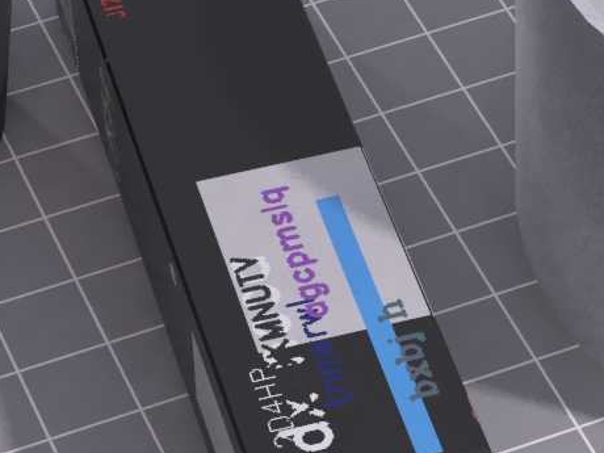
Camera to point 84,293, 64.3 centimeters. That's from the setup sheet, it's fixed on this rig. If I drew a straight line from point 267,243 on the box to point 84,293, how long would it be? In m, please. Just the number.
0.056
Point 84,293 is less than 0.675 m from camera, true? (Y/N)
Y
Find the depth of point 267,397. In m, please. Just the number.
0.575
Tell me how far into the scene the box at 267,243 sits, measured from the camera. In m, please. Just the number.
0.602
